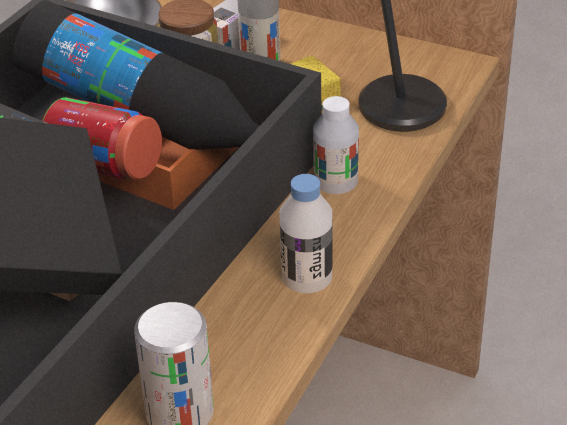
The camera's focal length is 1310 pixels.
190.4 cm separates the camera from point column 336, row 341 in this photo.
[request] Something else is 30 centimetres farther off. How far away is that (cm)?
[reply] 220.4 centimetres
